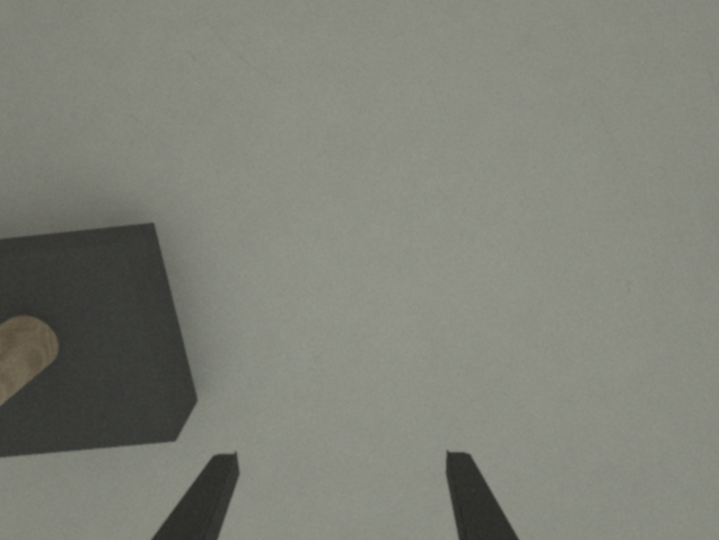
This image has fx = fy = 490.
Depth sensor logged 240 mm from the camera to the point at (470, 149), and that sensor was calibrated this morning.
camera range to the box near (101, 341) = 231 mm
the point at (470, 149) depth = 240 mm
